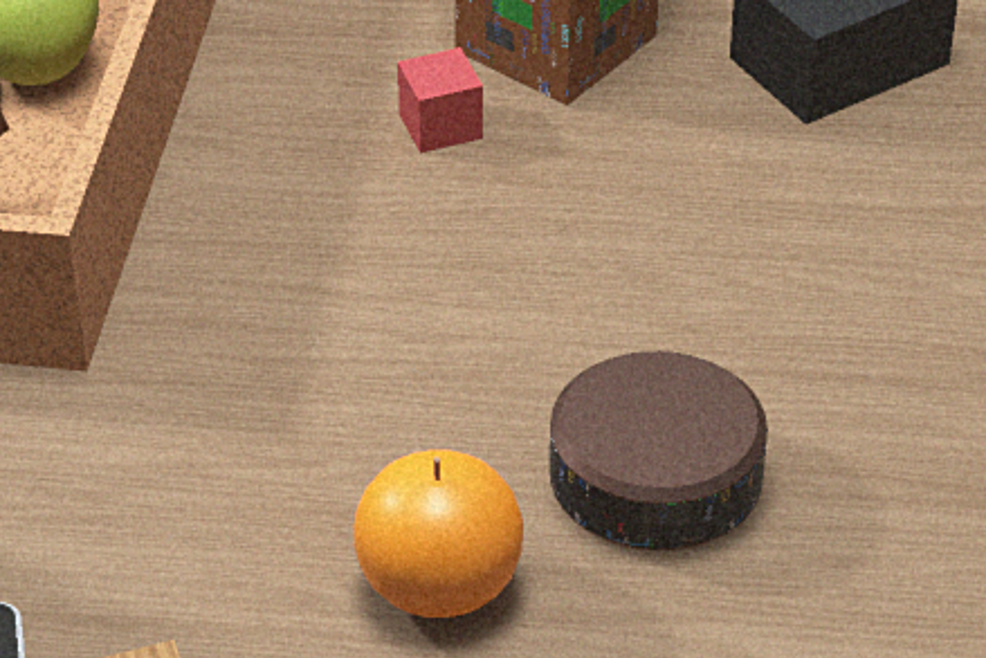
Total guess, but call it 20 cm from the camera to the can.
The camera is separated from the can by 114 cm.
